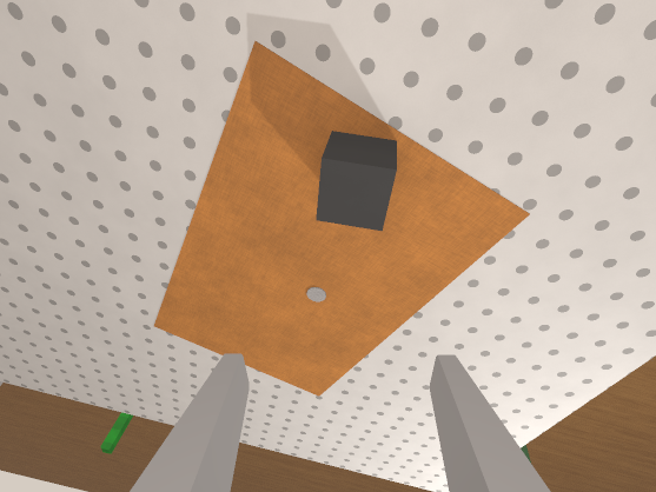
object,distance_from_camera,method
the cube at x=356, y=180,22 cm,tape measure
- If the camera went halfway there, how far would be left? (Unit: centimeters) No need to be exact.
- 11 cm
